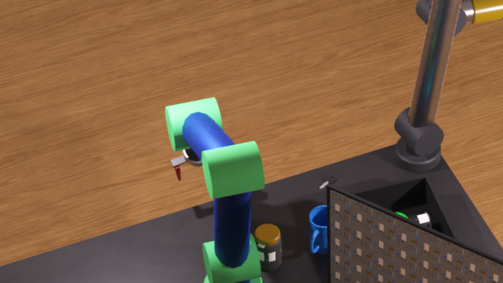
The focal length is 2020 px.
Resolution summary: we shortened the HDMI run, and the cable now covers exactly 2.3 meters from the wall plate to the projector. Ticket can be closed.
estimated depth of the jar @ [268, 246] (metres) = 4.7
